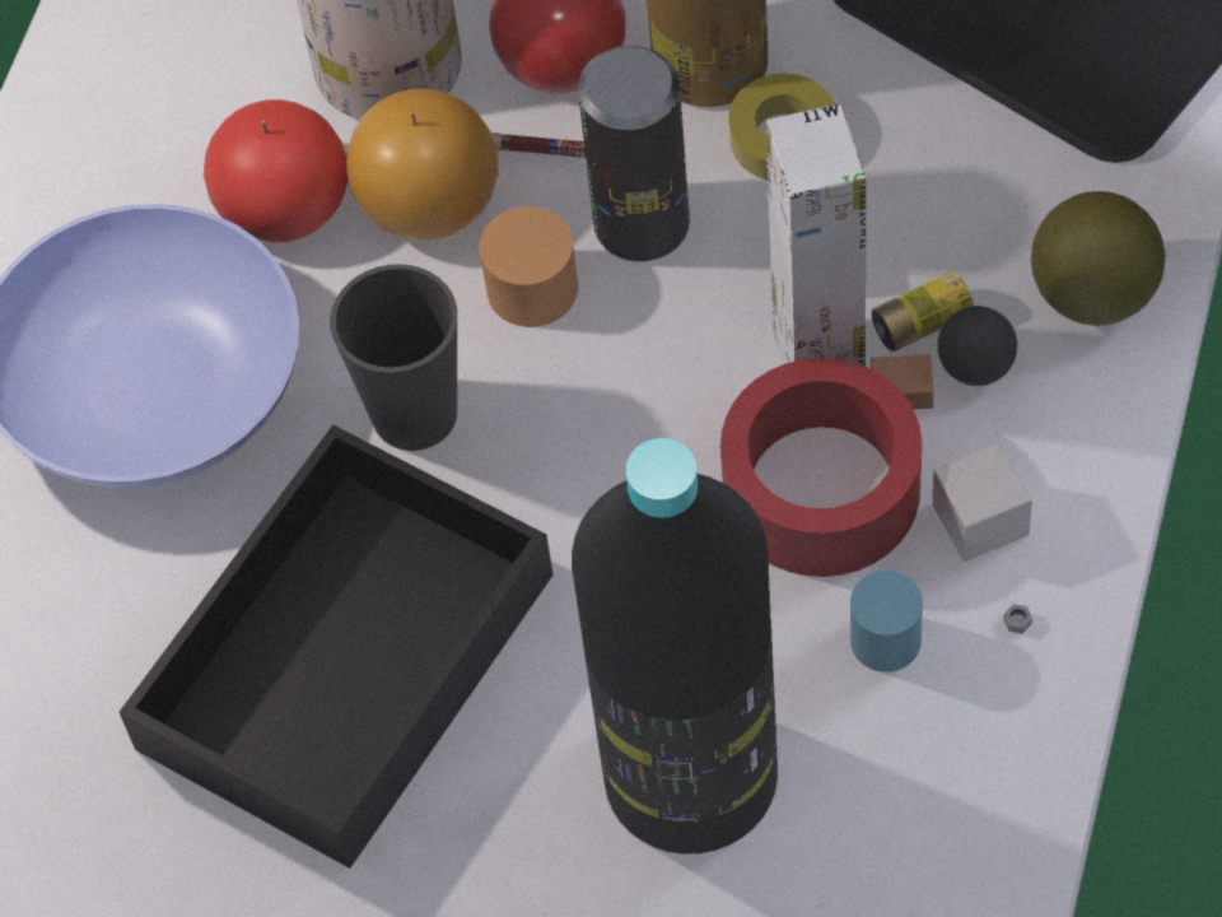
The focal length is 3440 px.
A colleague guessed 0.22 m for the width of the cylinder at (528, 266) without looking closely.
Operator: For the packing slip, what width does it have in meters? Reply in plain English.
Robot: The physical width of the cylinder at (528, 266) comes out to 0.05 m.
